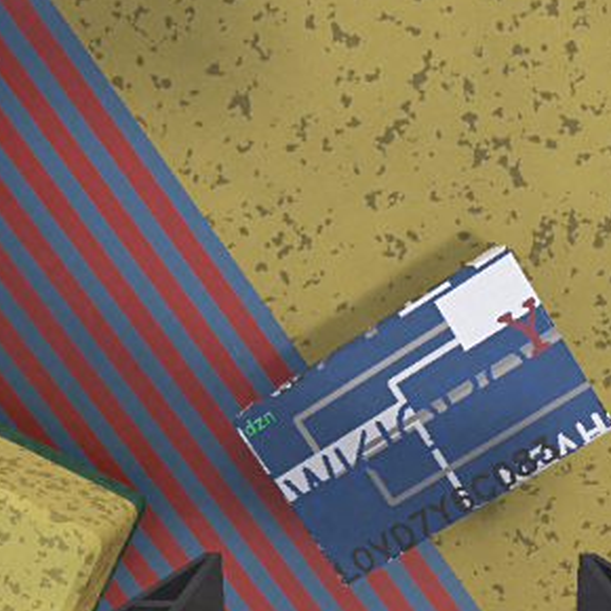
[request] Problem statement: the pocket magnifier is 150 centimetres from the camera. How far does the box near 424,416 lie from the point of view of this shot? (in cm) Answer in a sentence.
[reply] The box near 424,416 sits about 14.8cm away.
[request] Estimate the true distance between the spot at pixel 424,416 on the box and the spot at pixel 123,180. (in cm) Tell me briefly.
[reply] Roughly 9.1cm.
